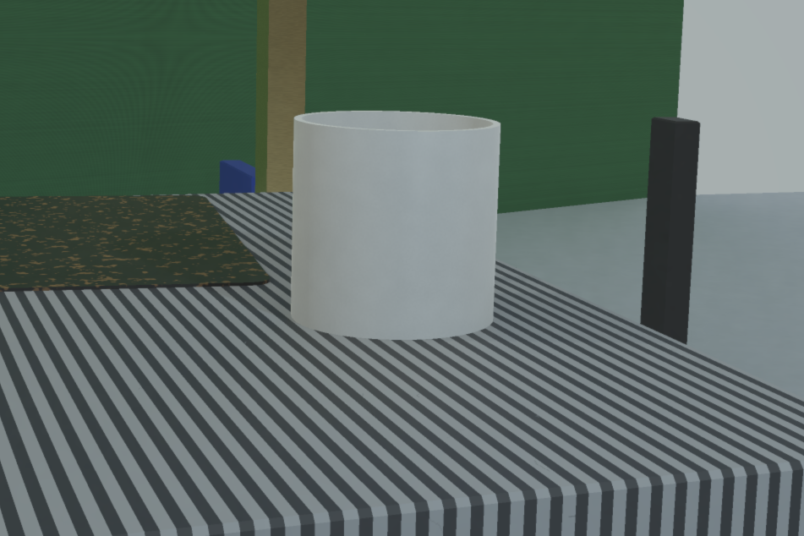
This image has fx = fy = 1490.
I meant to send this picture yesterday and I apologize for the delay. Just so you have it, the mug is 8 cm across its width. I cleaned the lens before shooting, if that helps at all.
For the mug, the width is 8 cm.
